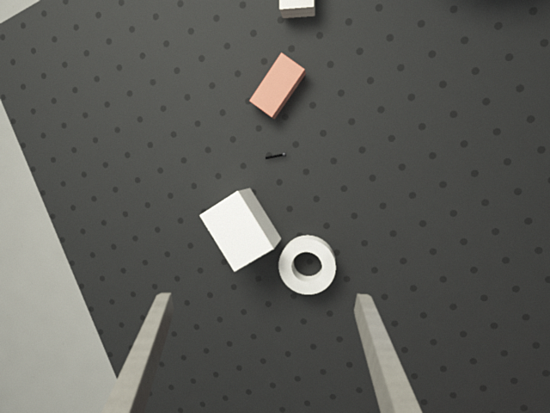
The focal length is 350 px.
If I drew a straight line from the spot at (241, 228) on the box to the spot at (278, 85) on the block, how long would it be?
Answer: The spot at (241, 228) on the box and the spot at (278, 85) on the block are 14.7 cm apart.
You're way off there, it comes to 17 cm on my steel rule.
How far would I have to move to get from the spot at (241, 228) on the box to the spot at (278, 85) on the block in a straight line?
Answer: As the crow flies, the spot at (241, 228) on the box to the spot at (278, 85) on the block is 17 cm.
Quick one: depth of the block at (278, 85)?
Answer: The camera sees the block at (278, 85) at a depth of 40.8 cm.
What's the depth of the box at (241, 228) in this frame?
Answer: The camera sees the box at (241, 228) at a depth of 39.3 cm.
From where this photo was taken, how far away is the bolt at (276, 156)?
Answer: The depth of the bolt at (276, 156) is 43.3 cm.
